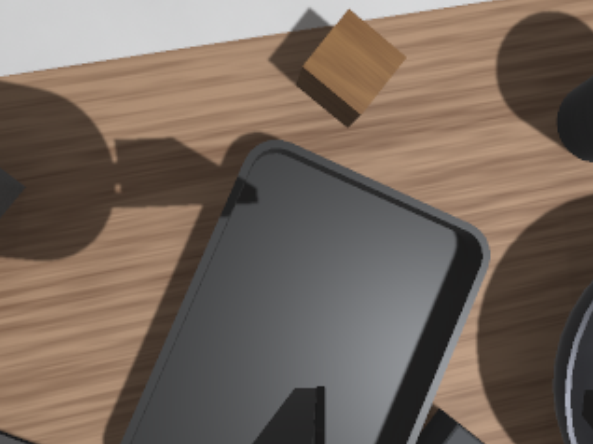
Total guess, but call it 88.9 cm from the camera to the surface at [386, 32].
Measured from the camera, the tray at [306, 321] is 35.4 cm away.
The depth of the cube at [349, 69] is 32 cm.
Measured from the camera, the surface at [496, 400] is 36.7 cm away.
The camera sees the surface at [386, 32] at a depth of 36.5 cm.
